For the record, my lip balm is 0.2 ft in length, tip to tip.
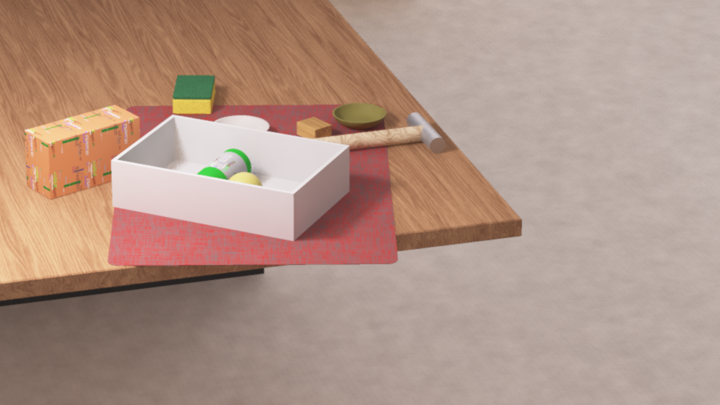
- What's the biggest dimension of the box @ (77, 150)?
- That's around 0.6 ft.
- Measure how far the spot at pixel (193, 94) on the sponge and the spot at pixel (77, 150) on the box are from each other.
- Estimated: 1.2 ft.
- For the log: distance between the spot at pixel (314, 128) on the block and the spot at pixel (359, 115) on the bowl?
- My estimate is 0.4 ft.
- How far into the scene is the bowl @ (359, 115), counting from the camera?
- Estimated at 15.1 ft.
